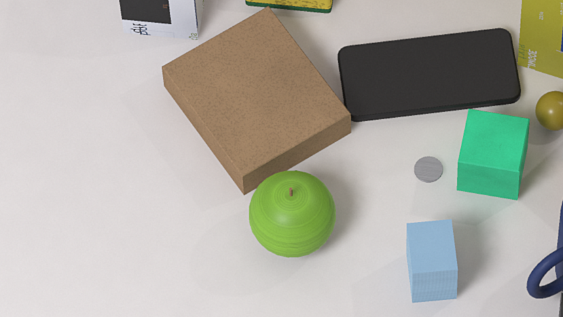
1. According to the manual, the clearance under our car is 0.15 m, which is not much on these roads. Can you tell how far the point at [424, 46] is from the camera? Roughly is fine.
Approximately 2.6 m
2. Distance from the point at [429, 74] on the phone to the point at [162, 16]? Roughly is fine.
Approximately 0.2 m
